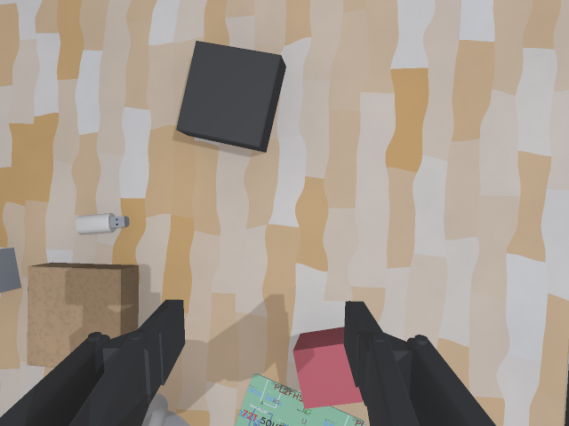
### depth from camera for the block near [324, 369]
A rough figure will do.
24 cm

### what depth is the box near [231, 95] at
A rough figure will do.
26 cm

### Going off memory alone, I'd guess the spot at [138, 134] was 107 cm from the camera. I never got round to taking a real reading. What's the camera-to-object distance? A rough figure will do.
30 cm

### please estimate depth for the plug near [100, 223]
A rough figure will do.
29 cm

